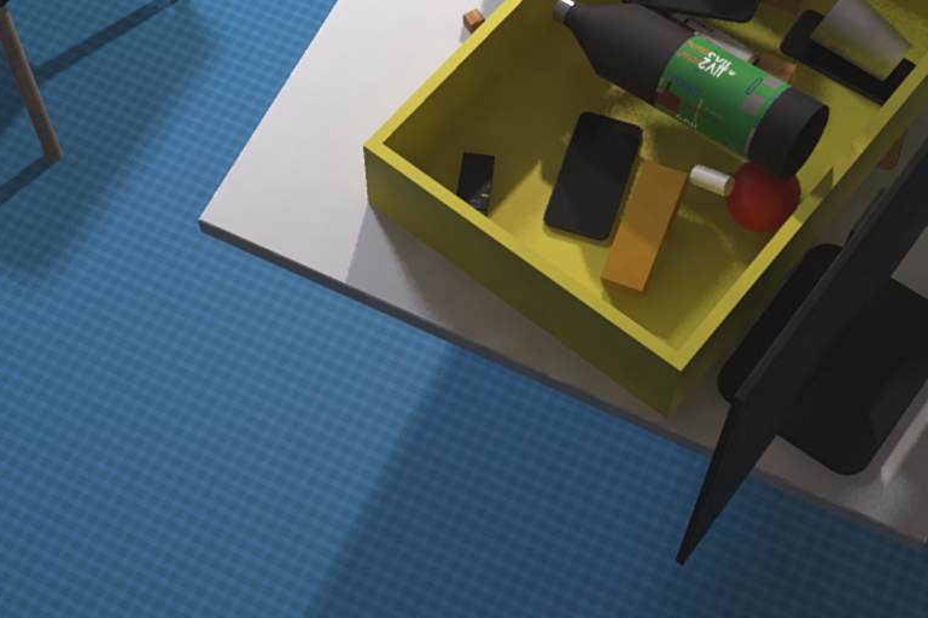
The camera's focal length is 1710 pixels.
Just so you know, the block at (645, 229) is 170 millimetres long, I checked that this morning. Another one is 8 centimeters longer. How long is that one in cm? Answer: 25 centimeters
